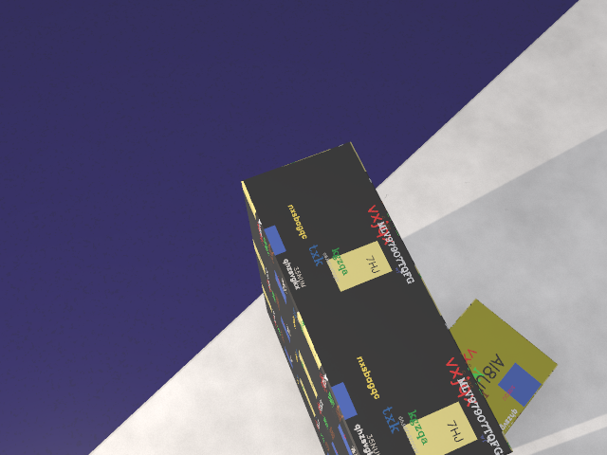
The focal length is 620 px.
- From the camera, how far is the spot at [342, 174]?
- 29.9 centimetres
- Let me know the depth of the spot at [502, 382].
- 44.5 centimetres
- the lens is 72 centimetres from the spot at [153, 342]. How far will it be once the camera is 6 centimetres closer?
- 66 centimetres
